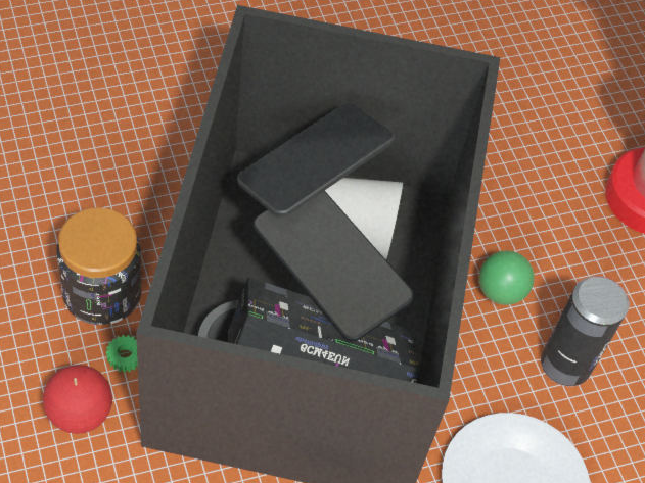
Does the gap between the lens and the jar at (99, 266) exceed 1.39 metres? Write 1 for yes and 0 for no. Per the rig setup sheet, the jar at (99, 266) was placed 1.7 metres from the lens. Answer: 1
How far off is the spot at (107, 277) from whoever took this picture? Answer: 1.72 metres
